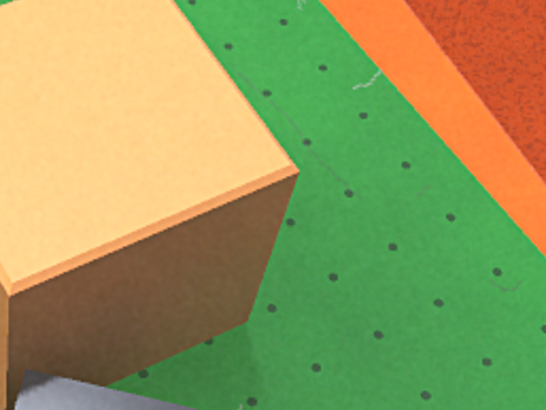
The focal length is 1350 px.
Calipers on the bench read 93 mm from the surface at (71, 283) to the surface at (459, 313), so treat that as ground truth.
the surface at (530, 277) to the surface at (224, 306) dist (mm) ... 66
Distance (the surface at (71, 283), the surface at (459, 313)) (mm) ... 93
